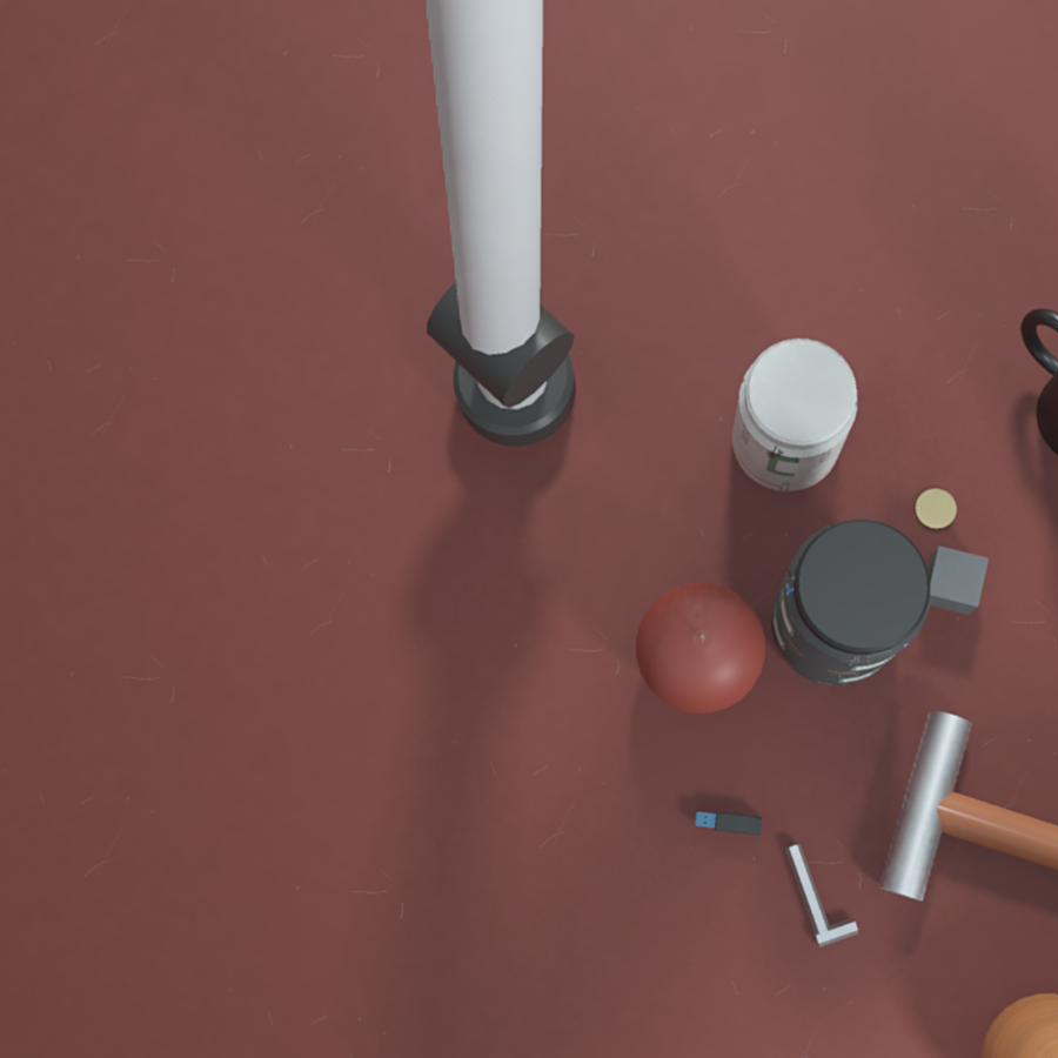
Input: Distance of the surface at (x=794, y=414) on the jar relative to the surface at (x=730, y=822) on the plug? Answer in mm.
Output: 249
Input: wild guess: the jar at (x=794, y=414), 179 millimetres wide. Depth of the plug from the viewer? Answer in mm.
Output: 927
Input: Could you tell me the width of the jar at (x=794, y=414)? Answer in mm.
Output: 66
